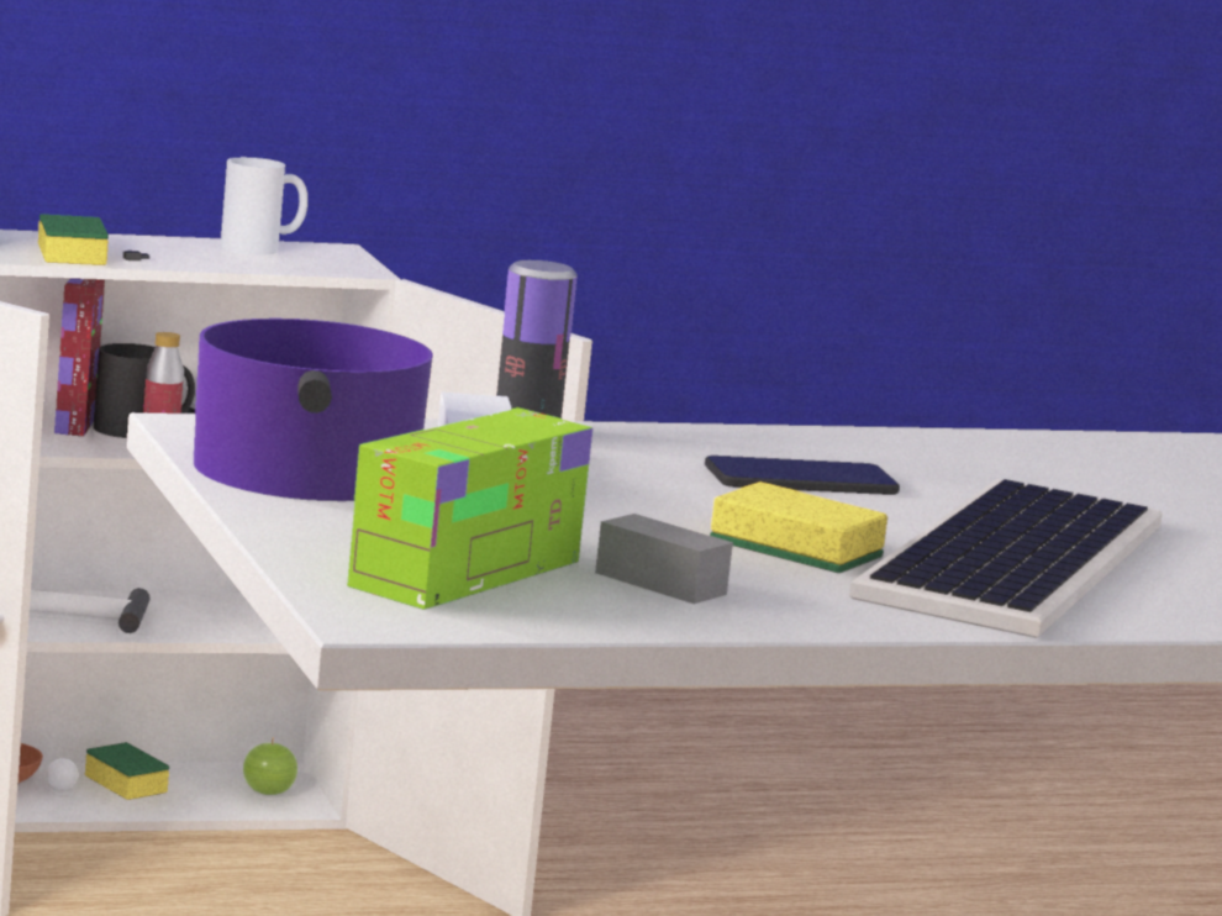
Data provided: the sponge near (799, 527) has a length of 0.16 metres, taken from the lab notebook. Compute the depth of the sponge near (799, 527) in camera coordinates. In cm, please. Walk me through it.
True size ≈ 16.0 cm (given)
Edge pixels: (713, 506), (882, 548)
Size in pixels = √((882 − 713)² + (548 − 506)²) = 174 px
Focal length ≈ 3230 px
Distance from the camera = focal length × true size ÷ size in pixels = 3230 × 16.0 ÷ 174 = 297.0 cm
